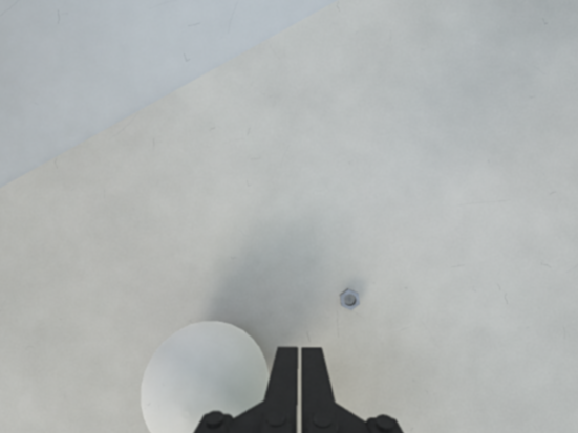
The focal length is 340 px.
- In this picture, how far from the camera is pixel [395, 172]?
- 18.7 cm
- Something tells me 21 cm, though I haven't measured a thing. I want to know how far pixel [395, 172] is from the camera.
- 18.7 cm
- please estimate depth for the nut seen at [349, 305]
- 18 cm
